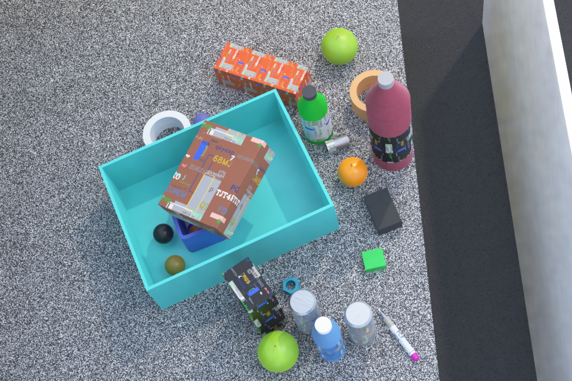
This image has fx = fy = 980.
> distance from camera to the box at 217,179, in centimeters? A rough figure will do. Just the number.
192
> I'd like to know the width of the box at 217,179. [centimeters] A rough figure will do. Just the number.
16
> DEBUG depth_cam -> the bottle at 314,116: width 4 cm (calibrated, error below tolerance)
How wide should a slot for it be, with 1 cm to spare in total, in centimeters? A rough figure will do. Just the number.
5
